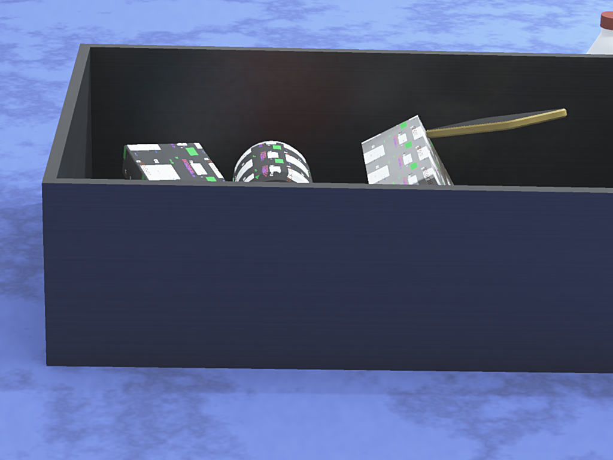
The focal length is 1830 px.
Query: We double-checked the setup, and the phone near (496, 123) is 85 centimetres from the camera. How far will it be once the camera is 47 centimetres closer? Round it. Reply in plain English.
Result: Going by the figure you gave, it's 38 centimetres.
